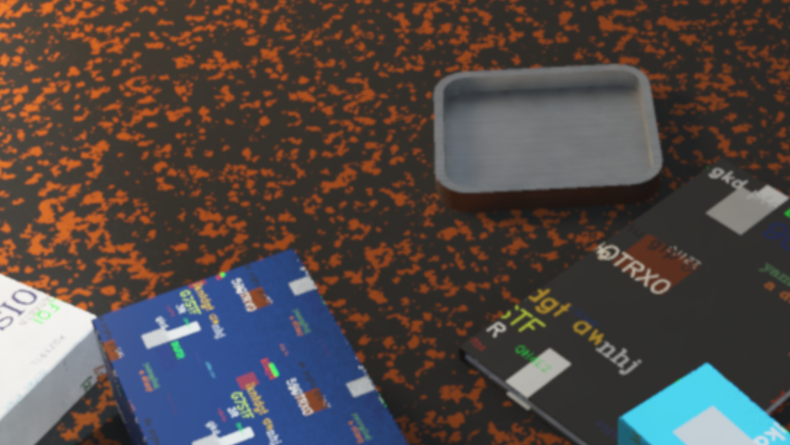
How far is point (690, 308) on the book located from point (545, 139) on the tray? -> 14.9 cm.
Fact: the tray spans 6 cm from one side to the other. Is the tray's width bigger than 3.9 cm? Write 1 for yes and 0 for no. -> 1
